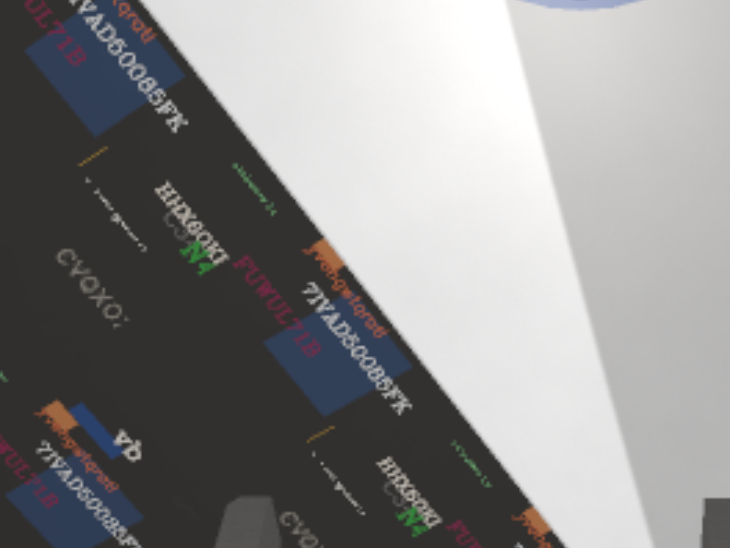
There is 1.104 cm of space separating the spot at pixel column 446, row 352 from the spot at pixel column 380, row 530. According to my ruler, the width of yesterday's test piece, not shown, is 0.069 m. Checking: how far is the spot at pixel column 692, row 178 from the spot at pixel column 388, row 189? 0.098 m
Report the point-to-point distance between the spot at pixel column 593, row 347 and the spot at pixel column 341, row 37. 0.132 m
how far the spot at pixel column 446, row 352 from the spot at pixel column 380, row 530 I think there's been a mix-up: it looks like 1.104 m, not 1.104 cm.
